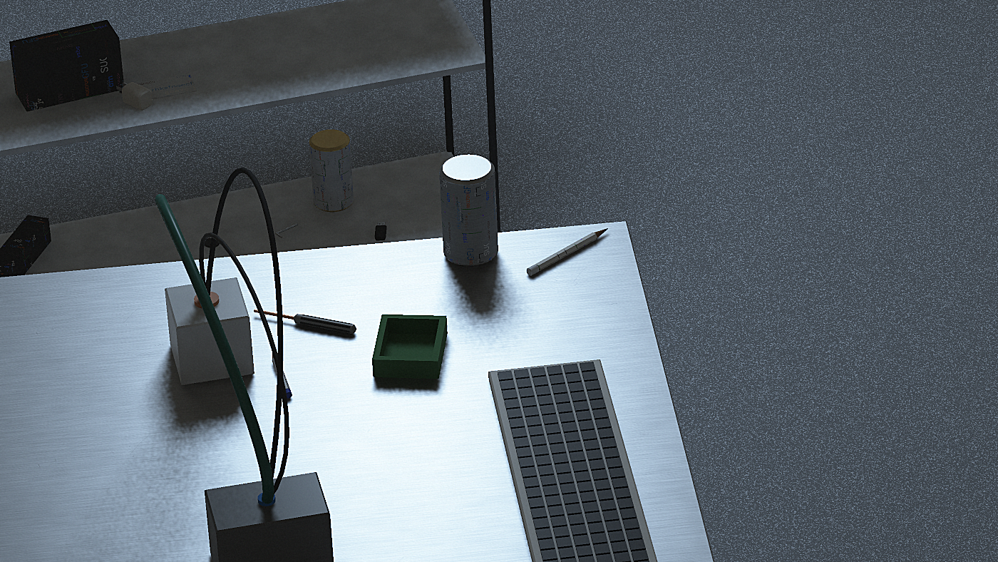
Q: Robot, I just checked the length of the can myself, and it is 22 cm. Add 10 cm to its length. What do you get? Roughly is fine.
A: That comes to 32 cm.
